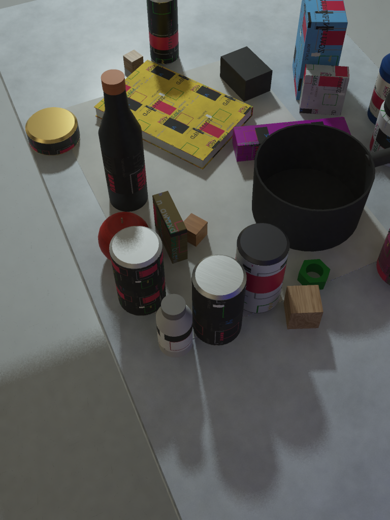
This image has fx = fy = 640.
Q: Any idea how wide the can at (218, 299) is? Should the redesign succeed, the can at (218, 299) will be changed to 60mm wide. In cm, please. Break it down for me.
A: Depth ≈ 78.5 cm
Edges: (192, 300), (244, 300)
Apparent size = 244 − 192 = 52 px
Actual size = depth × apparent size / focal length = 78.5 × 52 / 640 = 6.4 cm
